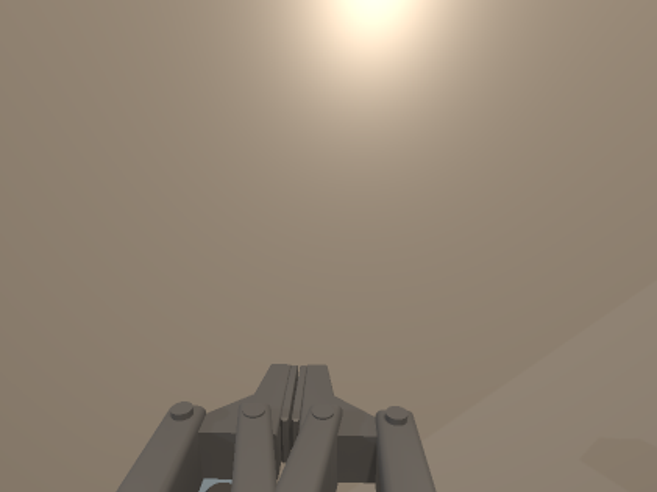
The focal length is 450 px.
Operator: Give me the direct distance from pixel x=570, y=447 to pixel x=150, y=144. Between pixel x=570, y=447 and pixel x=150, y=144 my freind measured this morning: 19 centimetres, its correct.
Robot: 19 centimetres
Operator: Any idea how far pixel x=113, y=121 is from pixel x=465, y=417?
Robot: 17.1 centimetres
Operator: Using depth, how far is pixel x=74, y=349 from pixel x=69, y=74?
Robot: Straight line: 10.5 centimetres.
